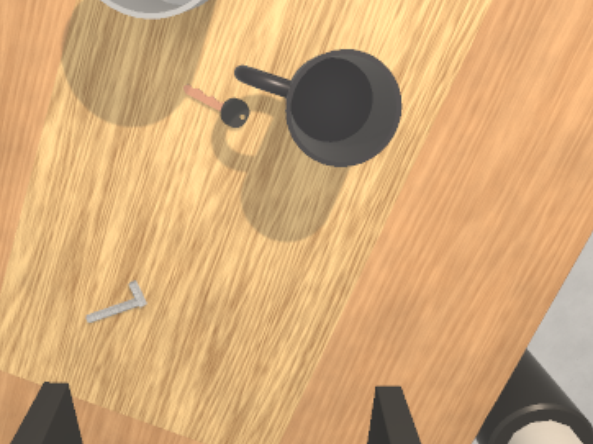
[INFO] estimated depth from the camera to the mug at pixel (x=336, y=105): 39.4 centimeters
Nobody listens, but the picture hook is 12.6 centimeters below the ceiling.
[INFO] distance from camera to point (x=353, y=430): 47.8 centimeters
